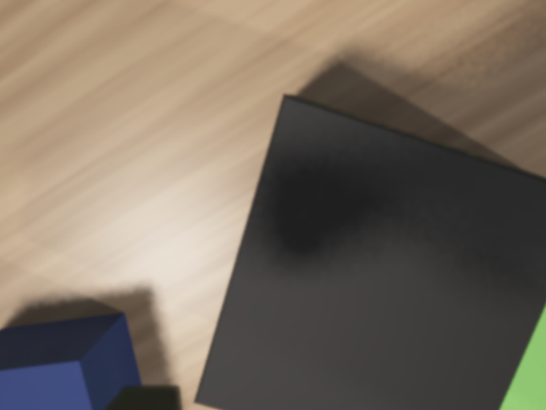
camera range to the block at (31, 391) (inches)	7
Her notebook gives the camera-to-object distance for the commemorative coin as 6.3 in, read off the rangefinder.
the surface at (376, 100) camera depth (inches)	7
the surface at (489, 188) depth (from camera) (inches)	5
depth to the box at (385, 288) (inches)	5
